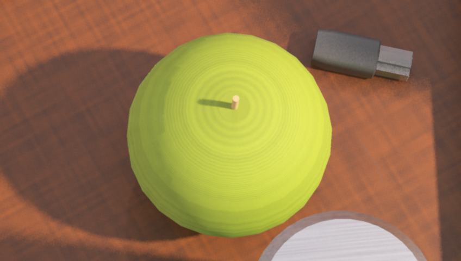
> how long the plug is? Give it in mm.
43
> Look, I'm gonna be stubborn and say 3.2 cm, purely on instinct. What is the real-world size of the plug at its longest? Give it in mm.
43
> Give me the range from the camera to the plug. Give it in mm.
648
